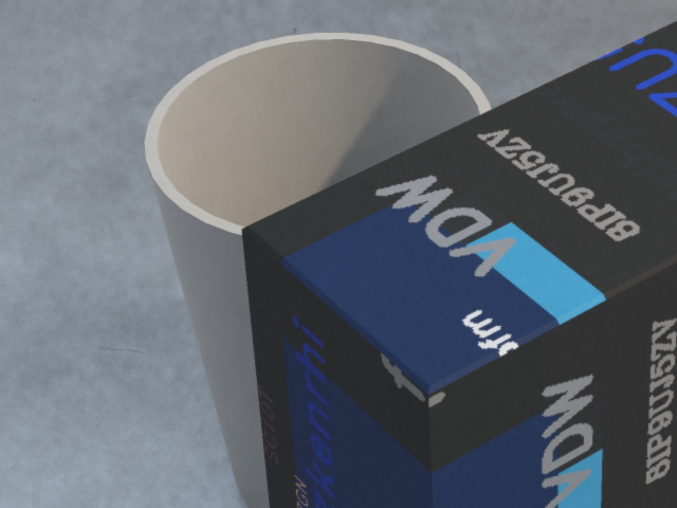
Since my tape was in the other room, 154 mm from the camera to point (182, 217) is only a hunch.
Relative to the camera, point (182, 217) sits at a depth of 555 mm.
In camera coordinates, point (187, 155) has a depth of 596 mm.
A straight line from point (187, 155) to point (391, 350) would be 225 mm long.
